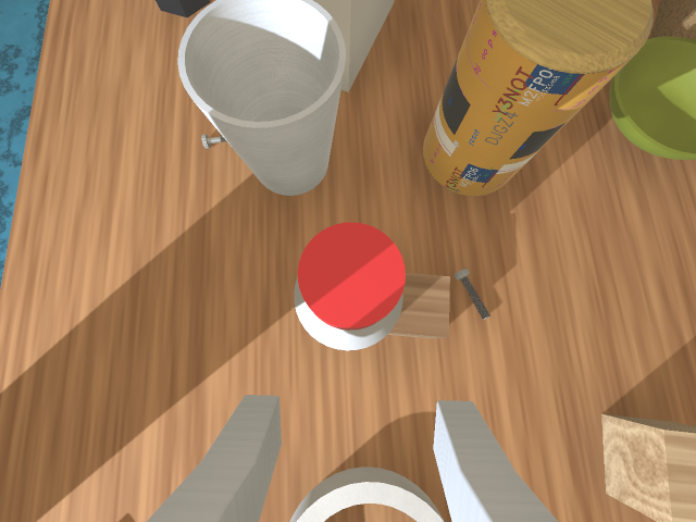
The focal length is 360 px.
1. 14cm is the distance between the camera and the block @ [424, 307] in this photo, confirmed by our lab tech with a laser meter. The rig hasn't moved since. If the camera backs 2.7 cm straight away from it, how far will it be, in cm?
16.7 cm
